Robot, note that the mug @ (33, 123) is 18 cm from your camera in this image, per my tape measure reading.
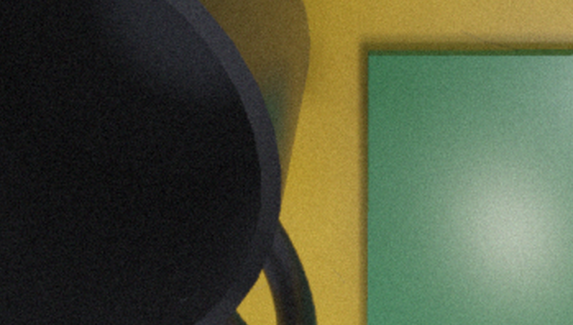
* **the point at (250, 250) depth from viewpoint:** 10.7 cm
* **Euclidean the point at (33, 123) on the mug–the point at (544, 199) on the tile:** 13.9 cm
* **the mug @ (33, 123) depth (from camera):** 18 cm
